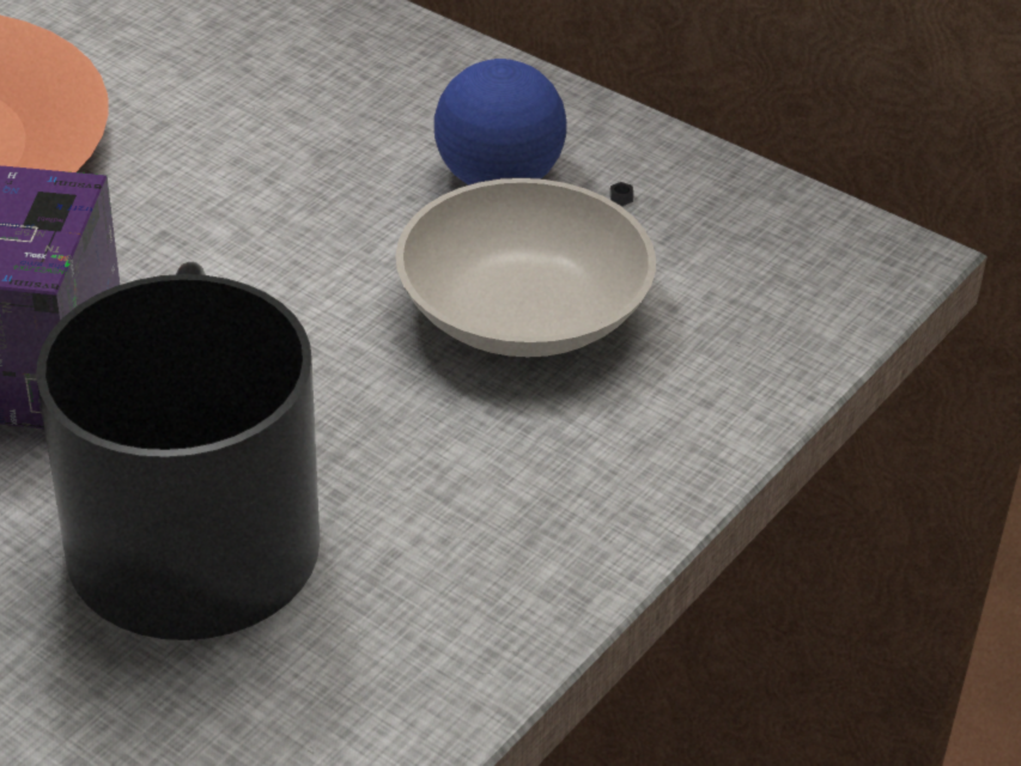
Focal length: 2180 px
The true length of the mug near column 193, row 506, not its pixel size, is 126 millimetres.
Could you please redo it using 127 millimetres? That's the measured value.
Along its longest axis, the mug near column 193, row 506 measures 127 millimetres.
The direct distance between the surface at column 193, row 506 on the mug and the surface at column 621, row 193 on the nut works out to 308 millimetres.
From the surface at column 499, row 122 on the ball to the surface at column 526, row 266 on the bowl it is 61 millimetres.
